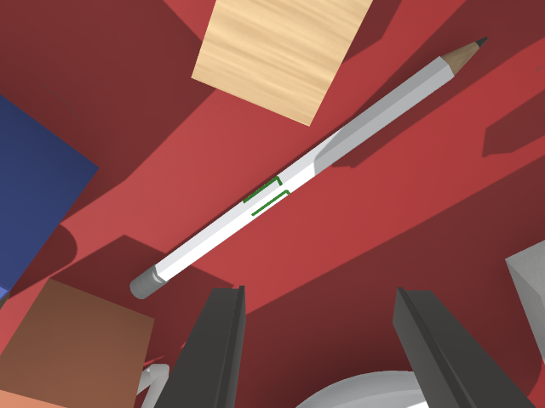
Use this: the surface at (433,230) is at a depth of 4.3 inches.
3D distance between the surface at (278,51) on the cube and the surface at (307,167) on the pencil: 1.3 inches
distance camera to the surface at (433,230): 4.3 inches
